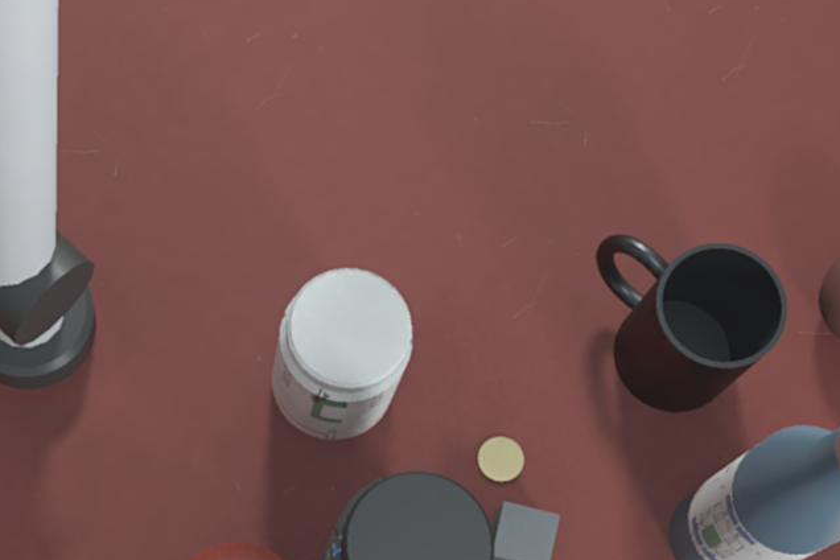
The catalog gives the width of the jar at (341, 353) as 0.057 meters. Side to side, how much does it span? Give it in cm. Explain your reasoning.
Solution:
Actual size = 5.7 cm (as stated)
No estimate is needed, so the answer is 5.7 cm.
